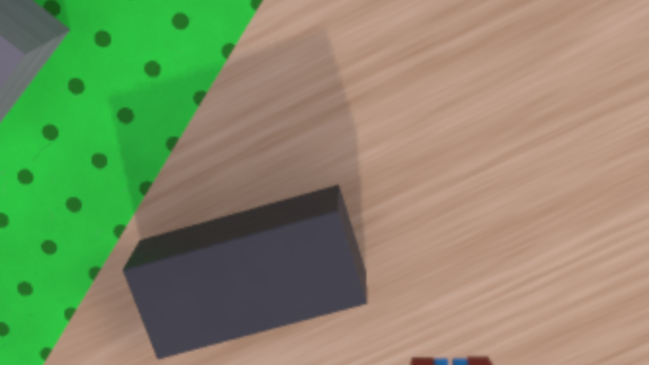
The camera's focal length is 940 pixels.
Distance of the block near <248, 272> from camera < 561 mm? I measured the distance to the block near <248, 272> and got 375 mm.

yes

